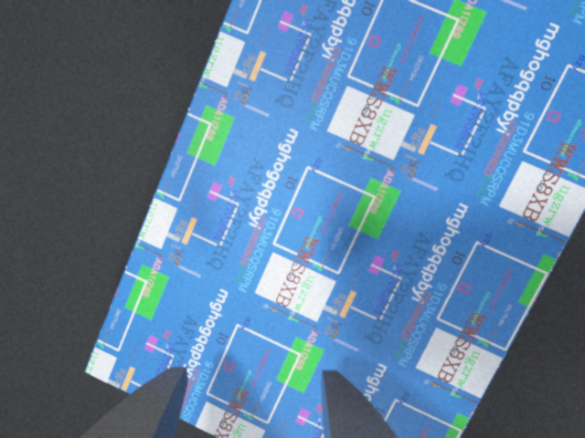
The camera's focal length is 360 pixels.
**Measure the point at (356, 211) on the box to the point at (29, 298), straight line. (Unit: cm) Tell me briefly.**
16.2 centimeters or so.

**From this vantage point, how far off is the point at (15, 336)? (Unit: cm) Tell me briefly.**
Roughly 17.6 centimeters.

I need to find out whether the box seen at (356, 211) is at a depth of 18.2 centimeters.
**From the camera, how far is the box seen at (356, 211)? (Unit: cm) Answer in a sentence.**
I'd estimate 12.9 centimeters.

